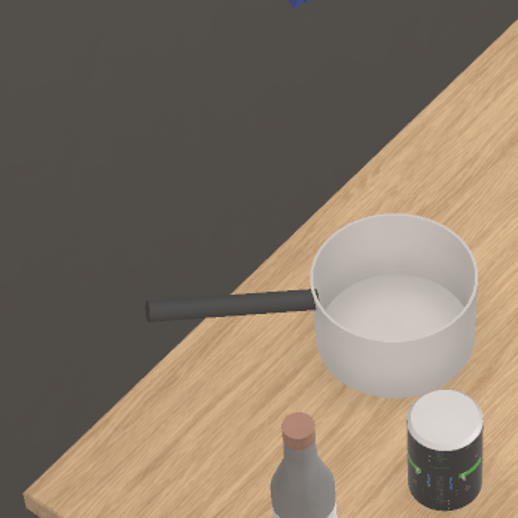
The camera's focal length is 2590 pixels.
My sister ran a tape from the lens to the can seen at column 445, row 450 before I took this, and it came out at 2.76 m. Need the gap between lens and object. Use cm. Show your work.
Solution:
Depth ≈ 276.0 cm (given)
There's nothing to calculate: the depth is 276.0 cm.
